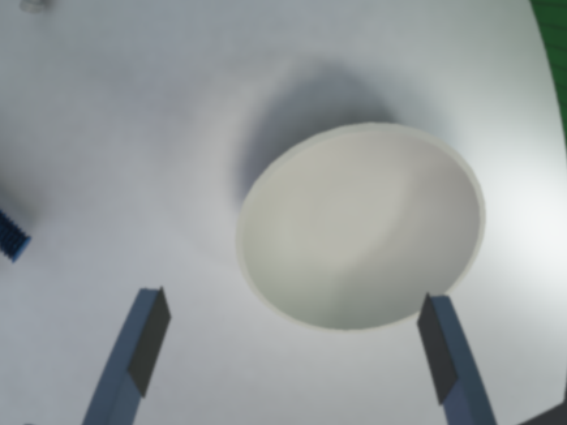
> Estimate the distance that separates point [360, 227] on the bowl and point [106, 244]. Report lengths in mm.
134 mm
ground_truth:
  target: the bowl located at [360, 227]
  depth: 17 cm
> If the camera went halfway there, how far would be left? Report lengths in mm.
85 mm
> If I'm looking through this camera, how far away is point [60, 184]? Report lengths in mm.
164 mm
